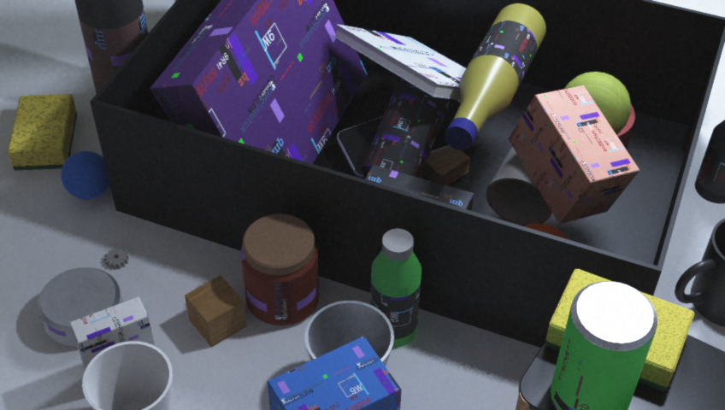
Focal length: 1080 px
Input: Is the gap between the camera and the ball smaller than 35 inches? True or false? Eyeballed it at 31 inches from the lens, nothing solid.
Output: False.
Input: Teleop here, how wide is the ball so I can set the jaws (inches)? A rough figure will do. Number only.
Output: 2
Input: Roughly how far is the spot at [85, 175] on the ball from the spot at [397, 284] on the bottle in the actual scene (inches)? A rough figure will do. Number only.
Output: 16
